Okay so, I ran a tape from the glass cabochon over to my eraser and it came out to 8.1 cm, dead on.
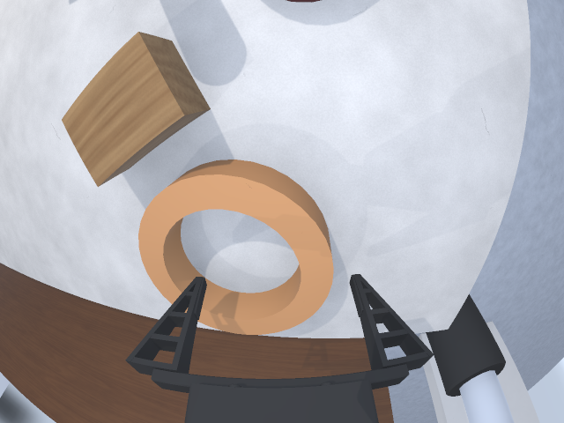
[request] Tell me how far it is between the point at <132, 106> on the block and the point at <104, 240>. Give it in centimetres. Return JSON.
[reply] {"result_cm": 12.3}
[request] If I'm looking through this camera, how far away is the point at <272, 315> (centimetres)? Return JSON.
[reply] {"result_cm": 13.9}
